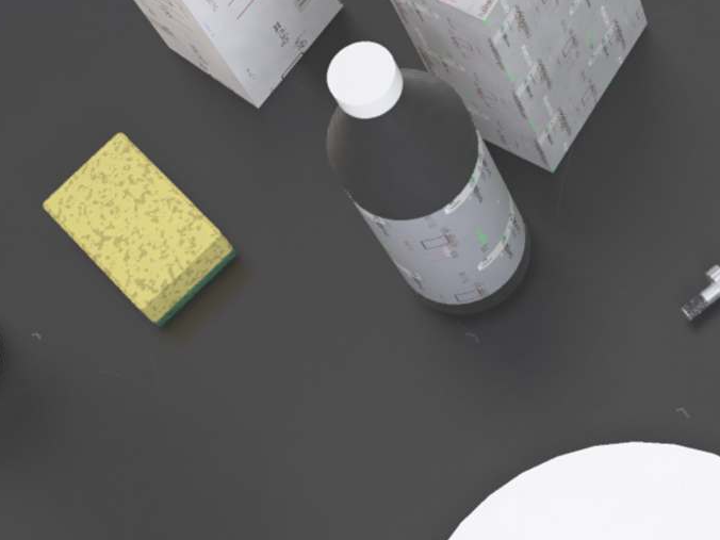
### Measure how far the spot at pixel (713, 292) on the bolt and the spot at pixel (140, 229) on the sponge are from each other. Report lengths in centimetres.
Around 29.8 cm.

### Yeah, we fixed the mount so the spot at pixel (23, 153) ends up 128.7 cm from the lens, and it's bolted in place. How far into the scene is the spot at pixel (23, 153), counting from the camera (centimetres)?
128.7 cm.

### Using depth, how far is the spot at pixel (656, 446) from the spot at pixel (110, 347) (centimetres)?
Around 31.4 cm.

